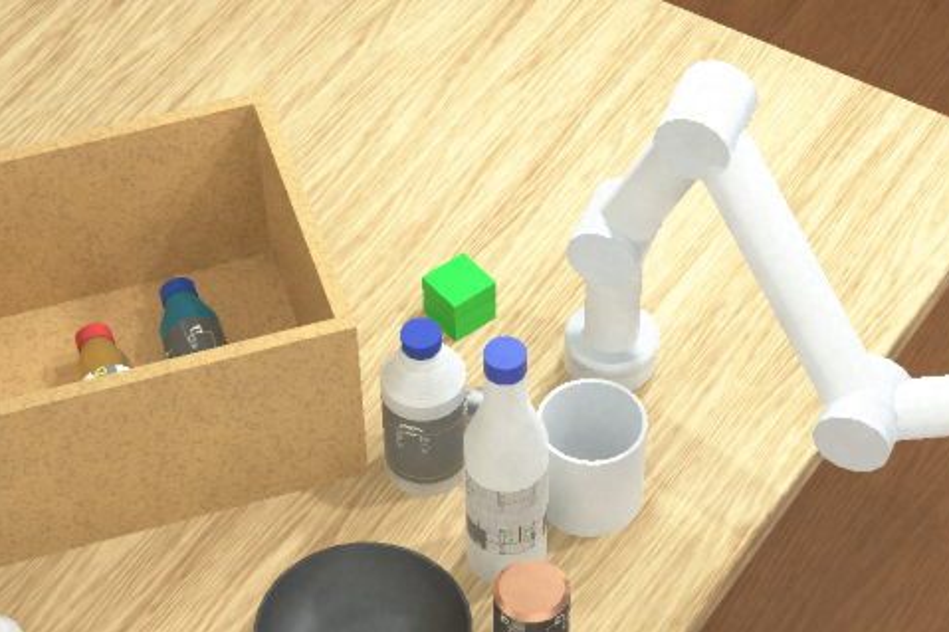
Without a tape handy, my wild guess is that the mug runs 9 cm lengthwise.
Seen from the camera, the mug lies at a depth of 194 cm.
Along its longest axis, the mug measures 12 cm.
